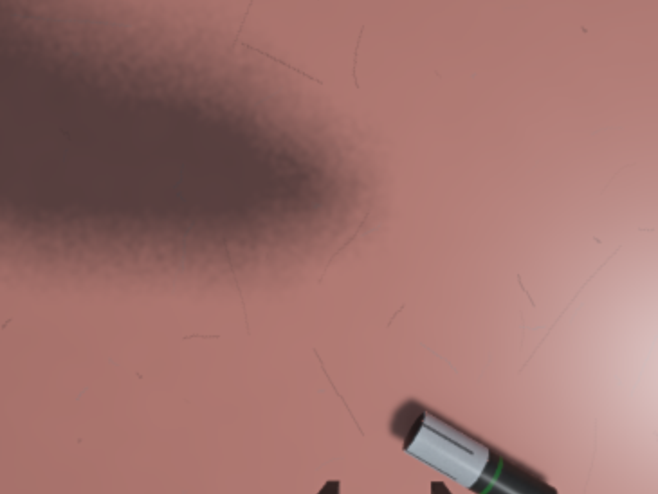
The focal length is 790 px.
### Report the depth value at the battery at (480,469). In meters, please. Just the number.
0.236

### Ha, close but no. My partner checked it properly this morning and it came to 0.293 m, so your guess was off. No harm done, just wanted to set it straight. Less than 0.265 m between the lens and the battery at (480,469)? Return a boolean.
false

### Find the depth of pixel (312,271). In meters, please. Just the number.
0.307

